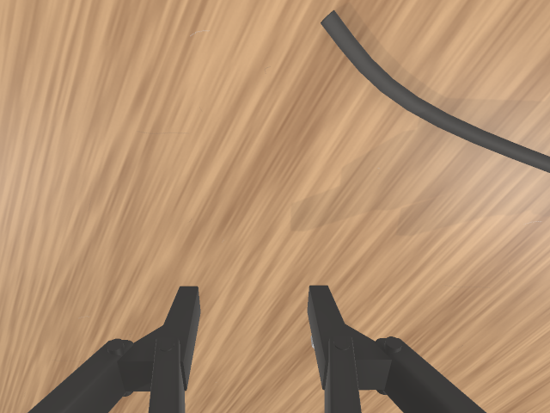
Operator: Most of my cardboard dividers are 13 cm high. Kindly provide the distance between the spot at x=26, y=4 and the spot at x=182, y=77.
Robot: Going straight from the spot at x=26, y=4 to the spot at x=182, y=77 covers 5.7 cm.
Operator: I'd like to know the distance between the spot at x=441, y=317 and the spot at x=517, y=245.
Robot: Measured in 3D, the distance from the spot at x=441, y=317 to the spot at x=517, y=245 is 4.9 cm.
